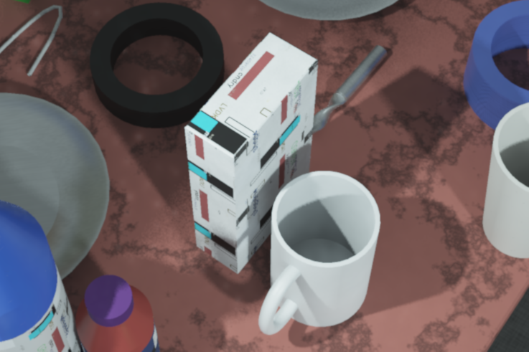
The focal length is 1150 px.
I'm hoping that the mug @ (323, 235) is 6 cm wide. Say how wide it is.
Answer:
6.7 cm
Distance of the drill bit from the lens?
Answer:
92.4 cm
